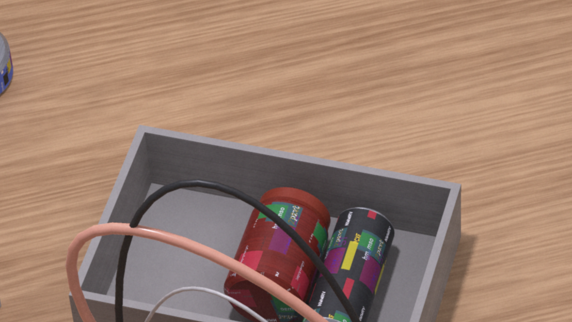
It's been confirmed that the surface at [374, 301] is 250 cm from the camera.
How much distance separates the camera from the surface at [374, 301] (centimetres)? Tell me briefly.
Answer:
That's 250 cm.
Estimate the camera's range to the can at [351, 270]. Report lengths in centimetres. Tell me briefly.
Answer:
It's 246 cm away.
